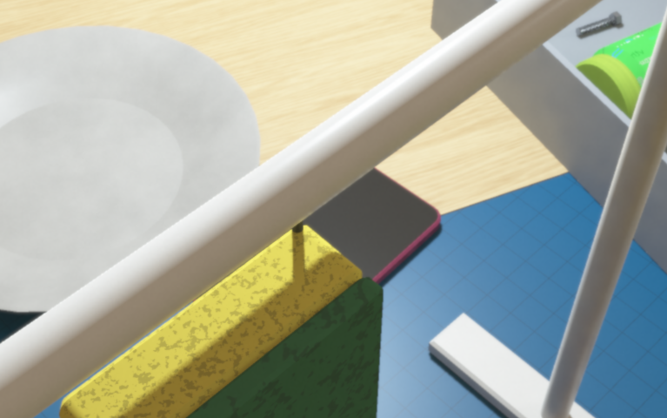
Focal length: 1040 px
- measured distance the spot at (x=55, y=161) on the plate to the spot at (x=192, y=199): 10 centimetres
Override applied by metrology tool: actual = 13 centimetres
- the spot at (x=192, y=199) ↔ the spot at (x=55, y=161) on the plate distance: 13 centimetres
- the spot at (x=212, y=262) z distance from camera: 27 centimetres
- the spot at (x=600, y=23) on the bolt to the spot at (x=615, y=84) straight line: 17 centimetres
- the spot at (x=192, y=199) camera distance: 86 centimetres
